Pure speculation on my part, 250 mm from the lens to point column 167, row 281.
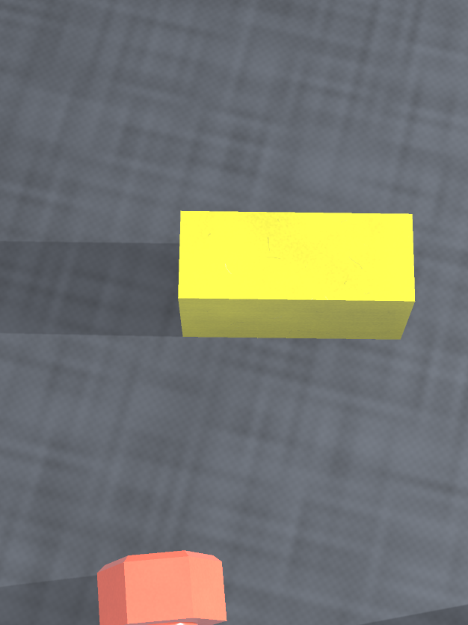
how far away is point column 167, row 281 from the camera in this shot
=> 423 mm.
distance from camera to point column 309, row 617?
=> 388 mm.
